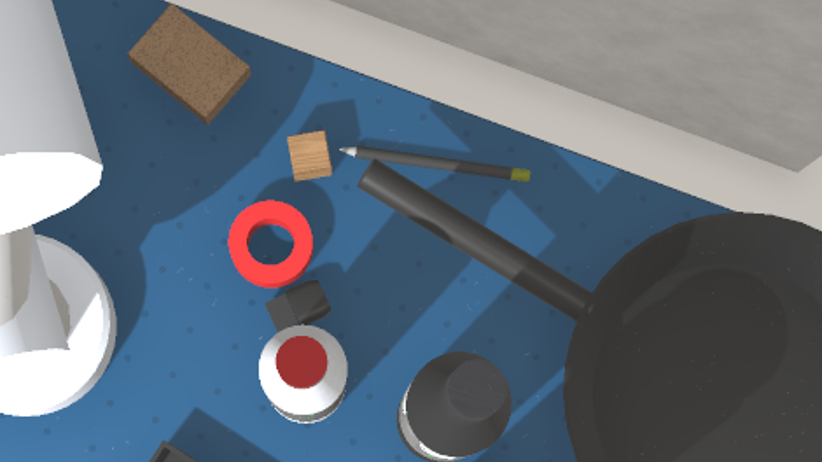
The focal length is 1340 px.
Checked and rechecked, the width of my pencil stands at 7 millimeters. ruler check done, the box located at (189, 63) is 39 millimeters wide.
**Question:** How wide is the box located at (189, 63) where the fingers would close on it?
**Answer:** 39 millimeters

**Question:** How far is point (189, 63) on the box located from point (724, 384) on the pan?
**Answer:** 345 millimeters

